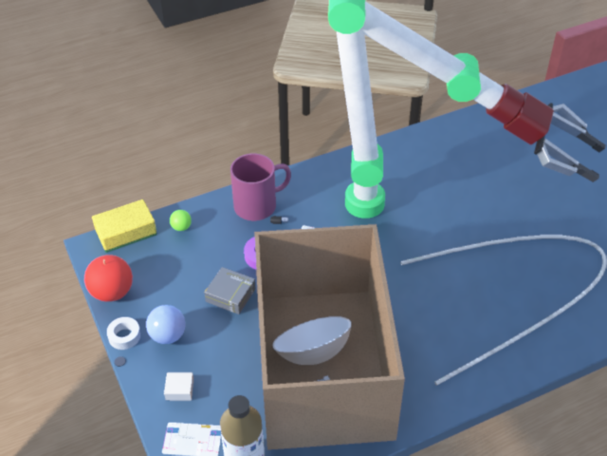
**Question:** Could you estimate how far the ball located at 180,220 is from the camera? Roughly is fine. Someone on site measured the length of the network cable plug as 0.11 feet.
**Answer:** ~5 feet

